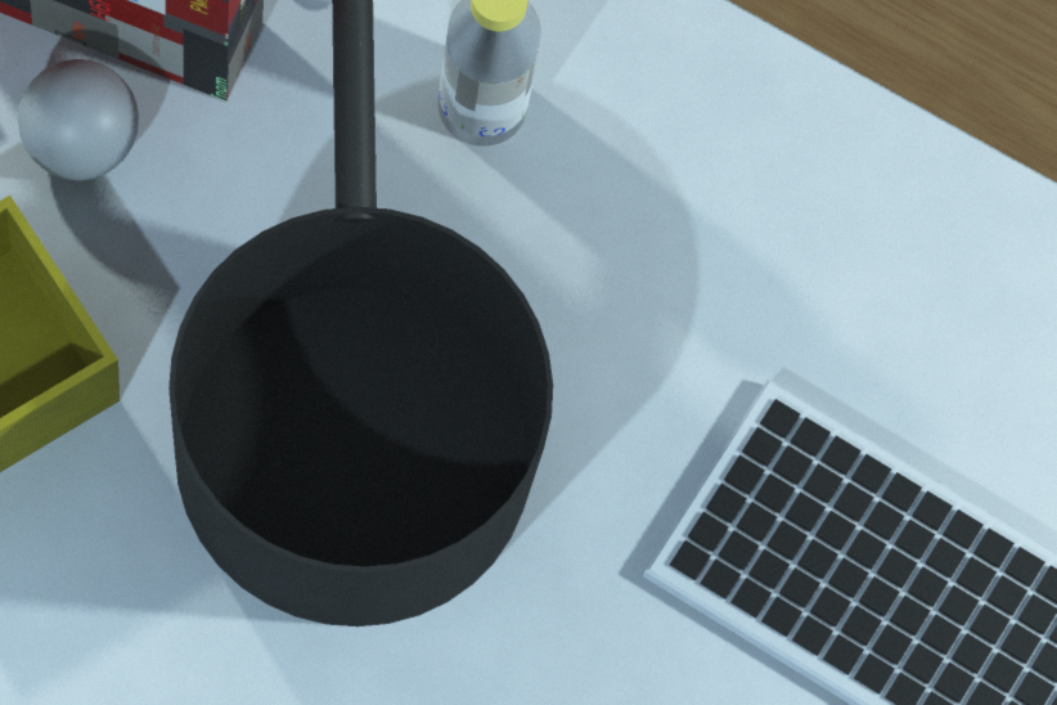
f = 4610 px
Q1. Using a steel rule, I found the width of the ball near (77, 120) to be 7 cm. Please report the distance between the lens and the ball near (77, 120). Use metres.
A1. roughly 2.69 meters

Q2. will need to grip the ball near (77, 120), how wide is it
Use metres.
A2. 0.07 meters

